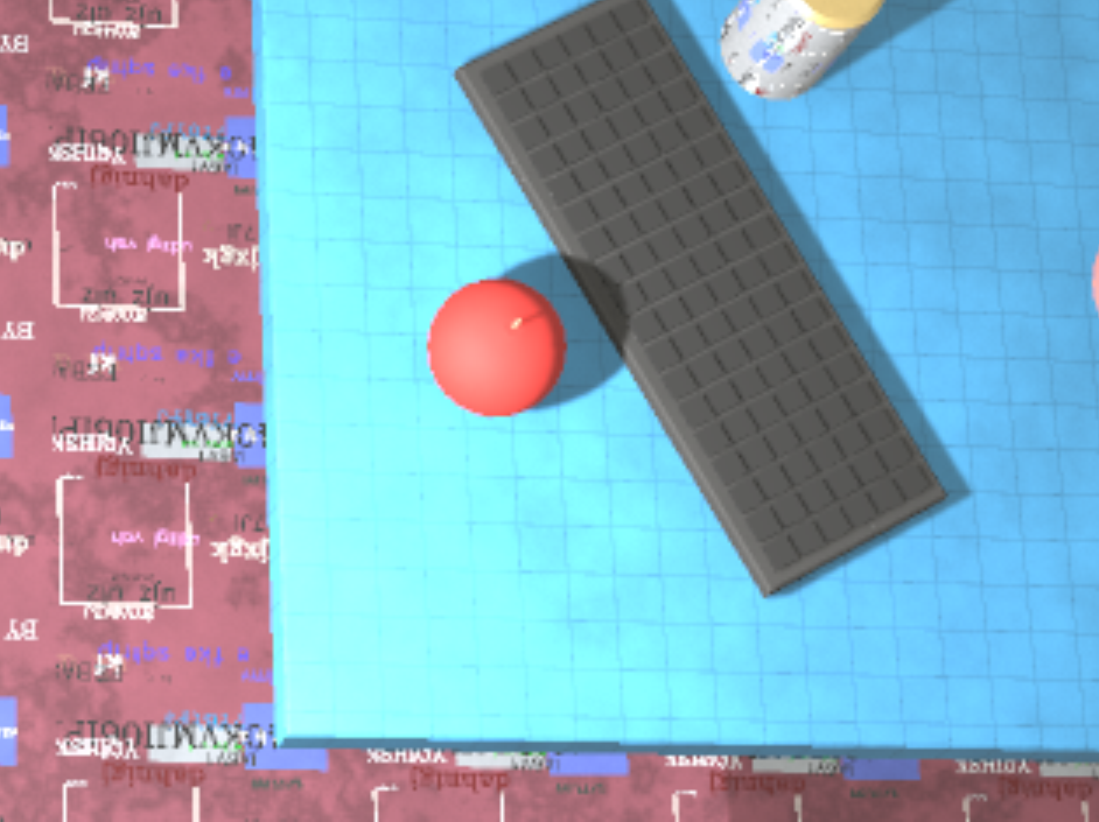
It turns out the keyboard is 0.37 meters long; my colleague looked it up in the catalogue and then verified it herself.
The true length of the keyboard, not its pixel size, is 0.37 meters.
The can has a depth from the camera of 3.02 meters.
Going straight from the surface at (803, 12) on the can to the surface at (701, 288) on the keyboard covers 0.18 meters.
